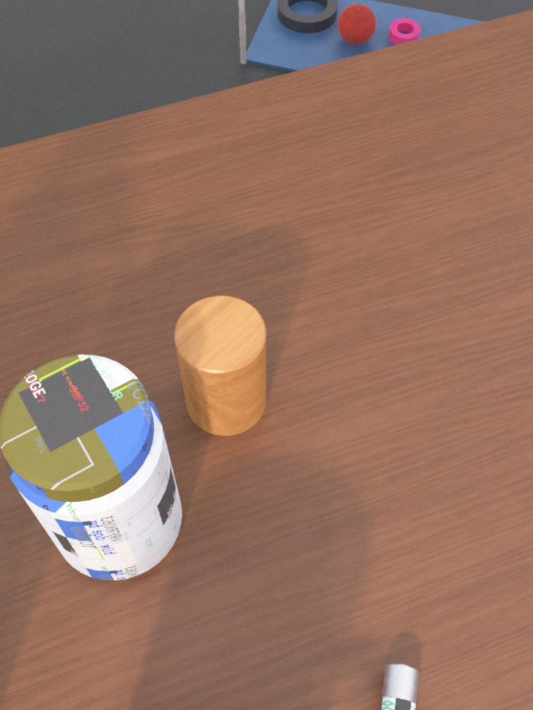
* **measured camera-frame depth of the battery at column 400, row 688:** 0.349 m
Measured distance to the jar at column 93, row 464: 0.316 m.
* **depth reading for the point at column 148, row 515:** 0.36 m
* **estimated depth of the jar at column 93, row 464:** 0.316 m
